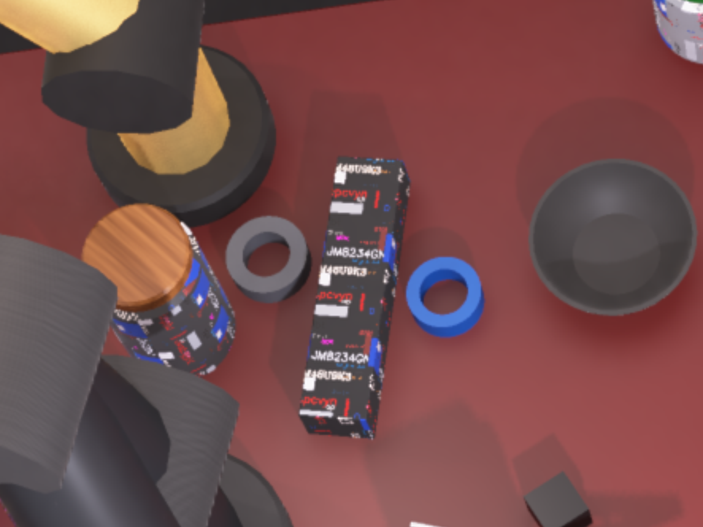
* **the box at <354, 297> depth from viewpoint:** 6.4 feet
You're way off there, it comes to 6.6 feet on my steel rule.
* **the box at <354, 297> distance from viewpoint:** 6.6 feet
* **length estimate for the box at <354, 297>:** 0.6 feet
